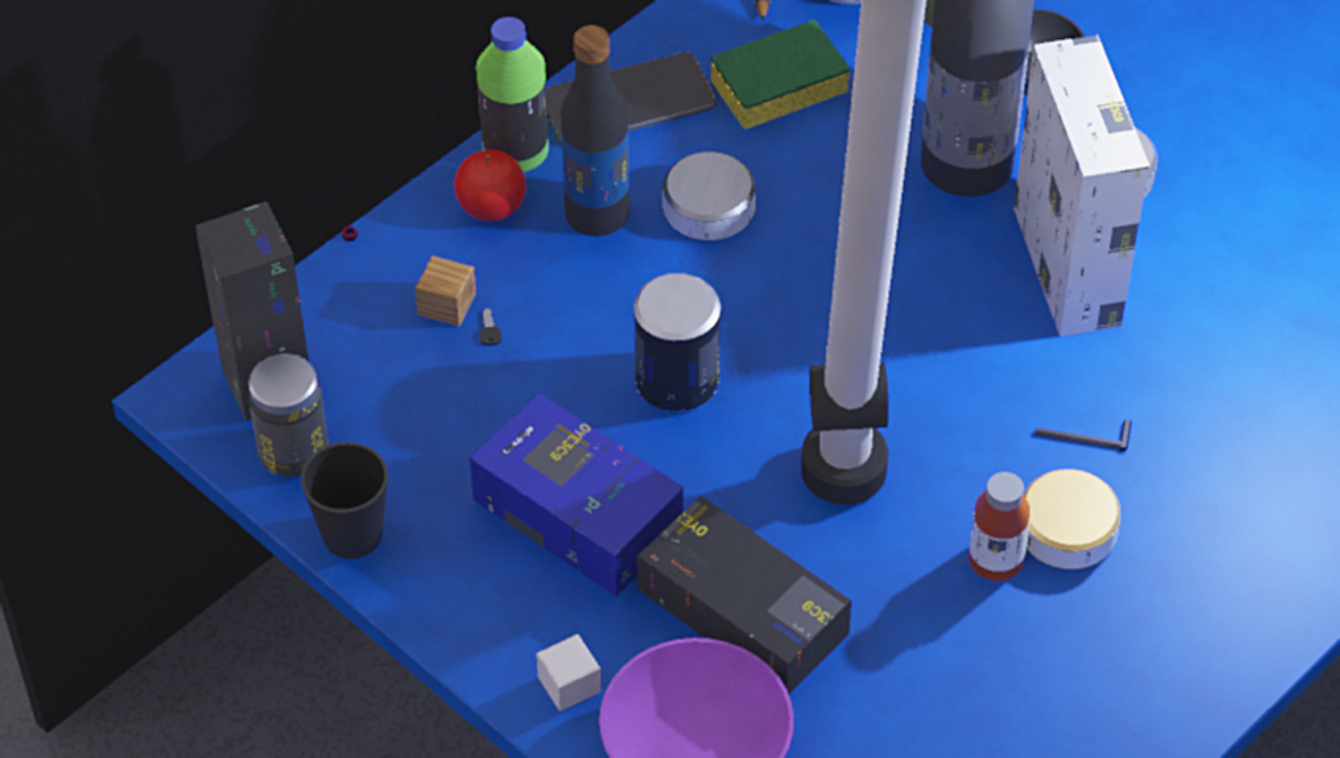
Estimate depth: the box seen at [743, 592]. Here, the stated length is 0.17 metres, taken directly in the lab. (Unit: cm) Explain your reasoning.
Physical size = 17.0 cm (from the question)
Edge pixels: (658, 535), (829, 654)
Size in the image = √((829 - 658)² + (654 - 535)²) = 208 px
Focal length ≈ 3250 px
Depth = focal length × physical size / size in the image = 3250 × 17.0 / 208 = 265.6 cm
